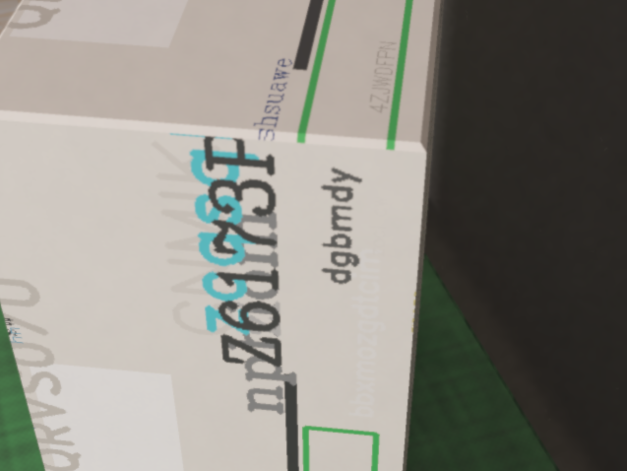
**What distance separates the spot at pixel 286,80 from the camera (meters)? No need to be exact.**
Approximately 0.14 m

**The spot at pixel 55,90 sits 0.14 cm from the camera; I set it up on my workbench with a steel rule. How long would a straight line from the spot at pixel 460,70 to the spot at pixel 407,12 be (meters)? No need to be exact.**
Approximately 0.26 m

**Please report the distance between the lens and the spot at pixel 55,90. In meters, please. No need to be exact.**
0.14 cm can't be right. It looks like about 0.14 m.

